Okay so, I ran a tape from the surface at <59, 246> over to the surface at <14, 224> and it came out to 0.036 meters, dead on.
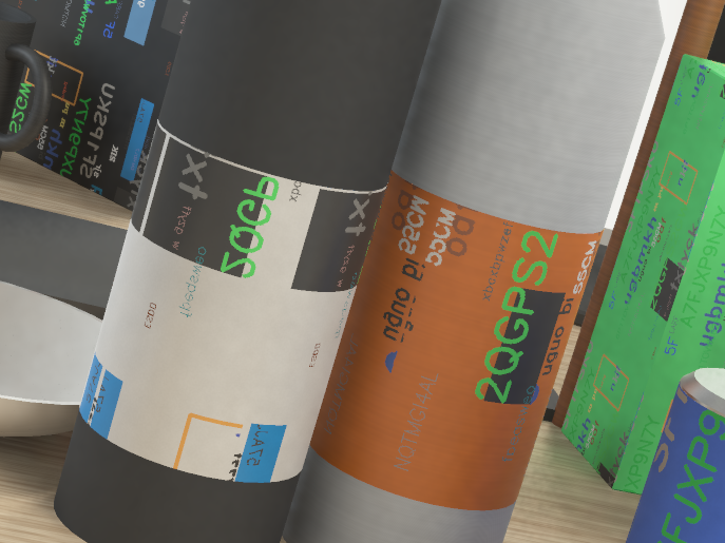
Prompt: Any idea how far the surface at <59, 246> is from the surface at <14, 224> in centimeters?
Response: 3.6 centimeters.

